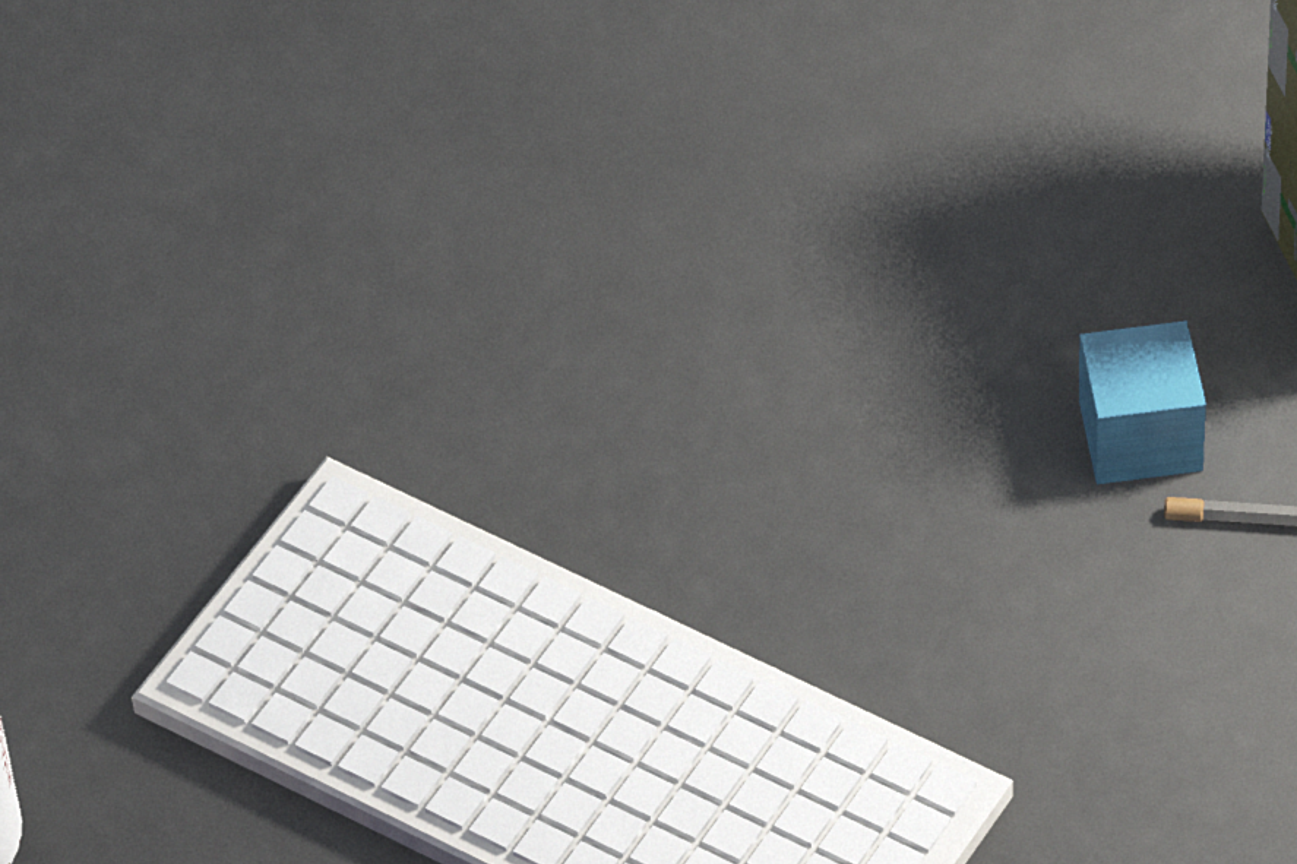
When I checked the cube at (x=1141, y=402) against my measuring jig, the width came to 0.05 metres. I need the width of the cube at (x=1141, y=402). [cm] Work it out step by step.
Physical size ~ 5.0 cm (your figure)
So the width is 5.0 cm.
